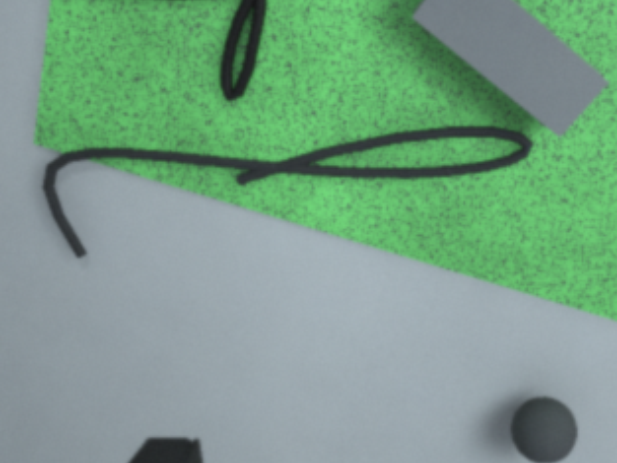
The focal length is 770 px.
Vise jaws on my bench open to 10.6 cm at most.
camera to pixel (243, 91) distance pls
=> 41.2 cm
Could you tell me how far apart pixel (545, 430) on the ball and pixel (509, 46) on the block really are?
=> 21.9 cm
